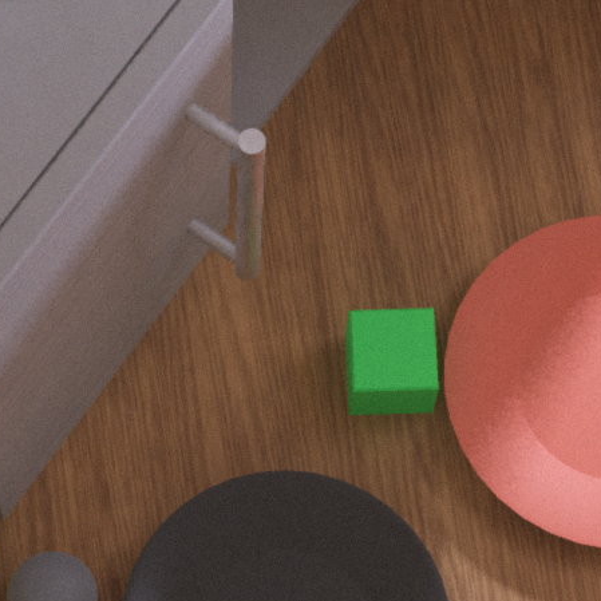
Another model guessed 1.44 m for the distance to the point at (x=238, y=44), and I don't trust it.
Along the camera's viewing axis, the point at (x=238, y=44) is 1.35 m out.
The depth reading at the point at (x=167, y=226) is 1.23 m.
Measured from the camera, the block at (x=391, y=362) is 1.27 m away.
